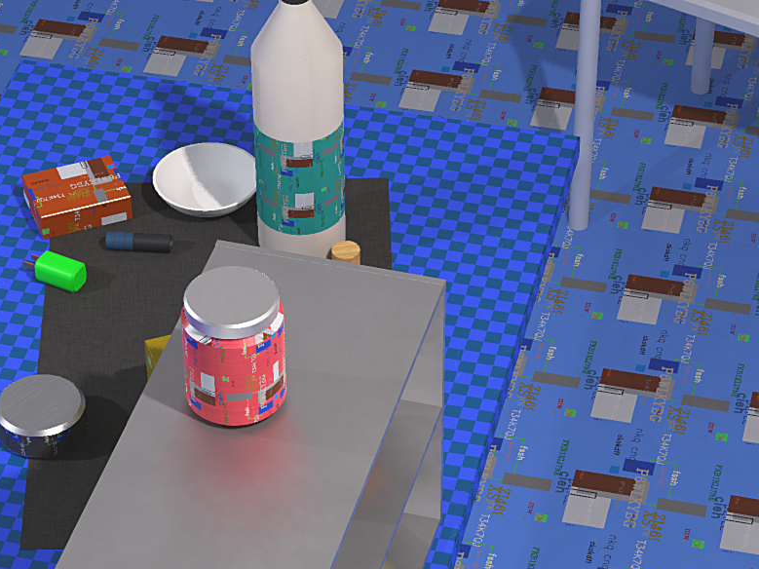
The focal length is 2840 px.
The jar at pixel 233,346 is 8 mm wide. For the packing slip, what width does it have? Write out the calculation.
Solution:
8 mm can't be right, so I'll go by the picture.
Depth ~ 221.0 cm
Edge pixels: (183, 349), (284, 342)
Size in the image = sqrt((284 - 183)**2 + (349 - 342)**2) = 101 px
Real size = depth * size in the image / focal length = 221.0 * 101 / 2840 = 7.9 cm
